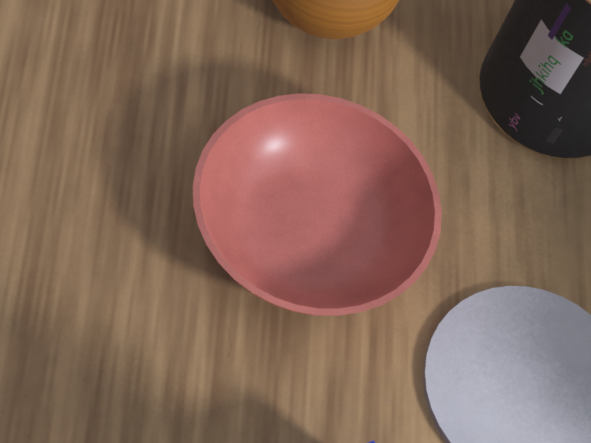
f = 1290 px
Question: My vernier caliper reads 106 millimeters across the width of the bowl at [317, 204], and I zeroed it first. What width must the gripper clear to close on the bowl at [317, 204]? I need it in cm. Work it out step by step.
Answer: Actual size ≈ 10.6 cm (from the question)
There's nothing to calculate: the width is 10.6 cm.
